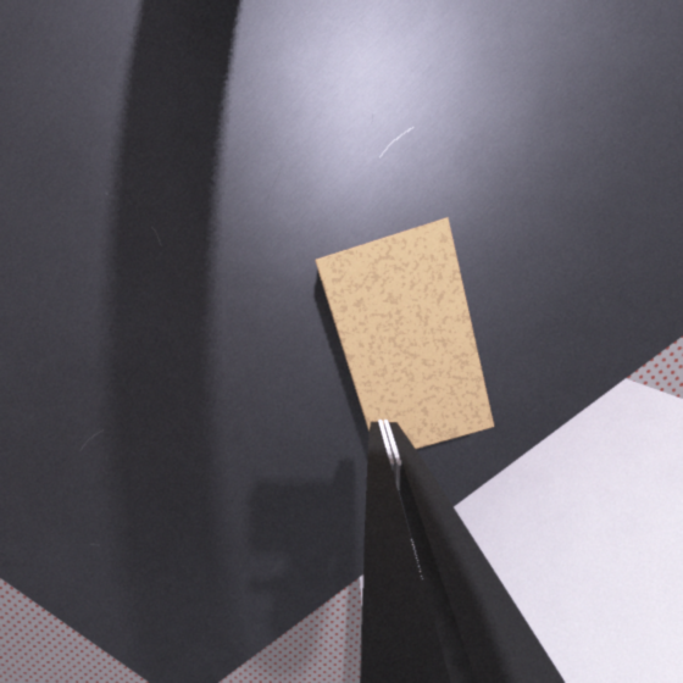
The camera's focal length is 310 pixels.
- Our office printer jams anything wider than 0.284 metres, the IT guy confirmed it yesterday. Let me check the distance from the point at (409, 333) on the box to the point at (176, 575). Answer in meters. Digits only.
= 0.332
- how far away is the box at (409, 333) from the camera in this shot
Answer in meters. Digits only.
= 0.216
